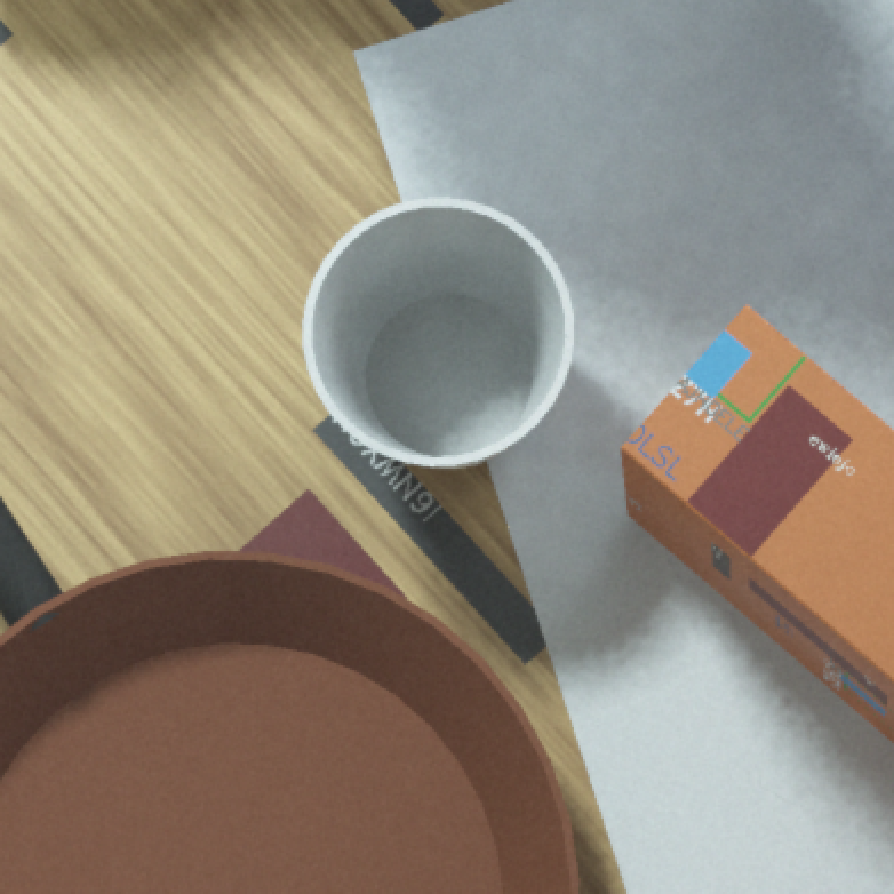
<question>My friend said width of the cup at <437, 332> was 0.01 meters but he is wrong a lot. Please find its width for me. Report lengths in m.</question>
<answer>0.09 meters.</answer>
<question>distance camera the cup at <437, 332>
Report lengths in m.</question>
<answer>2.89 meters.</answer>
